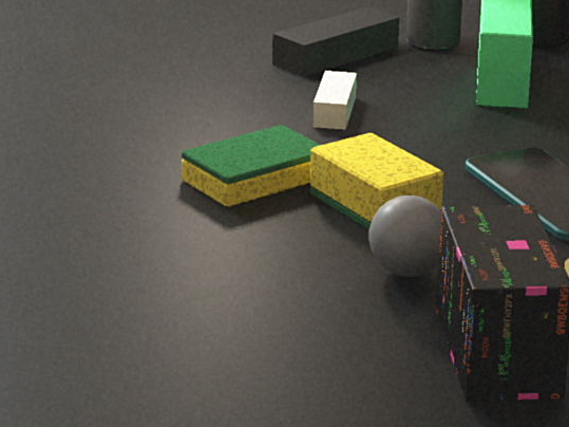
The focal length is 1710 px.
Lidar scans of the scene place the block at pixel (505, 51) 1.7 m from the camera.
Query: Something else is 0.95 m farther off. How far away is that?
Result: 2.65 m
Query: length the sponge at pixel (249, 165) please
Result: 0.11 m
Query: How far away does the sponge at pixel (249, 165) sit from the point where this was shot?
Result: 1.49 m
